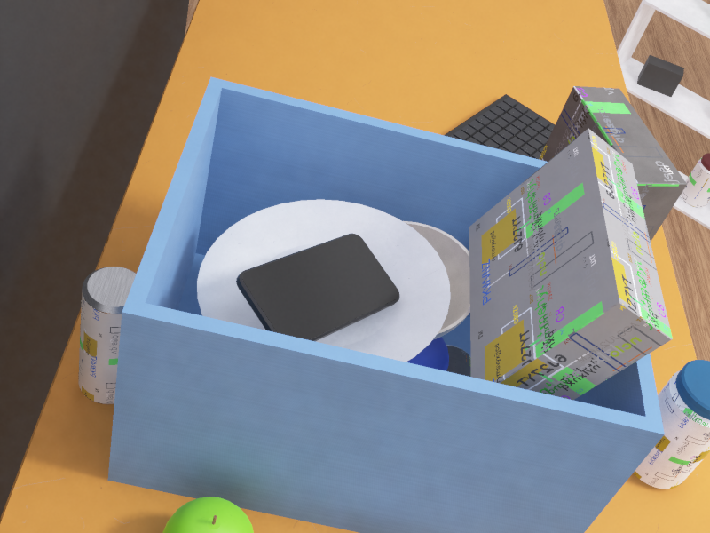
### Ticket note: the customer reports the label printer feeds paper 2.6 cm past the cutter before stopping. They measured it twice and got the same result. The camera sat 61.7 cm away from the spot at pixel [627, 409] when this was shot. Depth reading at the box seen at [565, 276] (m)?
0.607m.

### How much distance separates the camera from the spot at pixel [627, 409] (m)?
0.617m.

